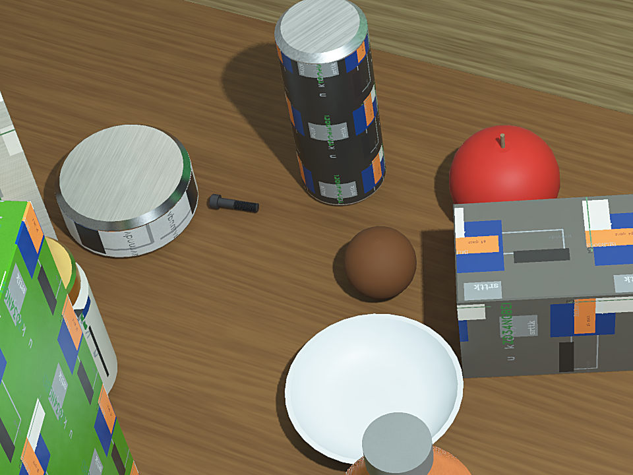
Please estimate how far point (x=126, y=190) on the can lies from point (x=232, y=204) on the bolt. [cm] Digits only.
6.7
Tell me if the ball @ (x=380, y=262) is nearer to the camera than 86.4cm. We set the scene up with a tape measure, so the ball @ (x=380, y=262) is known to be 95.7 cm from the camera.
No.
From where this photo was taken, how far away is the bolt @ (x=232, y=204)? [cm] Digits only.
103.7
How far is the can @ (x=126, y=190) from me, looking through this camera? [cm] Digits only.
101.7
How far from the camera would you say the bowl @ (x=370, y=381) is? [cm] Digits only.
95
